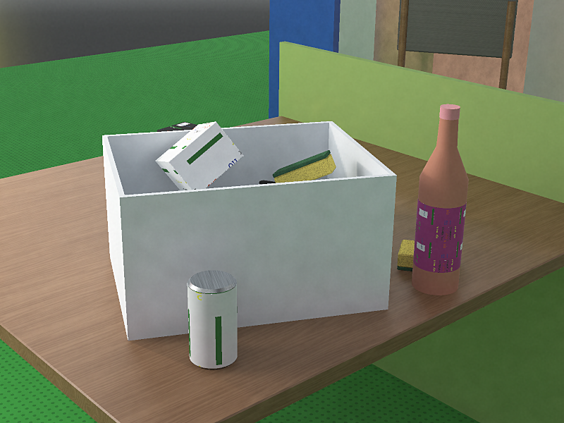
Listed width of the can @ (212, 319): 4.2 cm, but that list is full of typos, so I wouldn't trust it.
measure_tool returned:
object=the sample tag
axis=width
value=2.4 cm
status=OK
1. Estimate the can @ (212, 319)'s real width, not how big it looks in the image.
It measures about 6.4 cm.
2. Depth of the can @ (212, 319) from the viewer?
I'd say 114.6 cm.
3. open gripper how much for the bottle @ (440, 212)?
I'd estimate 7.4 cm.
